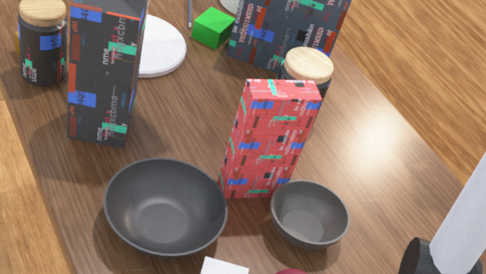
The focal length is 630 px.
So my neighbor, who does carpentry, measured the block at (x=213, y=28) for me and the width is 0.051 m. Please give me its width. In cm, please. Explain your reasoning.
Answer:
True span ≈ 5.1 cm (as stated)
Answer: 5.1 cm
